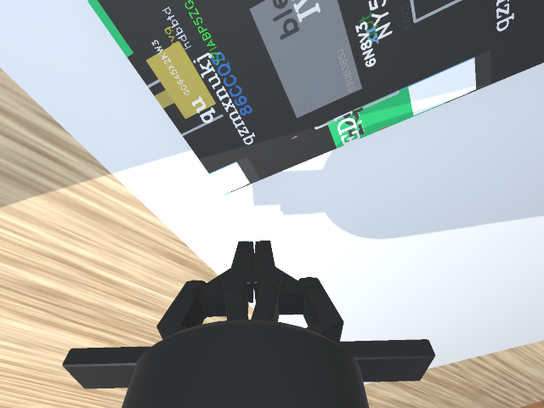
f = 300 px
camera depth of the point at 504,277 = 205 millimetres
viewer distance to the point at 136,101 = 127 millimetres
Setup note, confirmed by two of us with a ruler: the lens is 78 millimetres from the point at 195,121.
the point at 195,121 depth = 78 millimetres
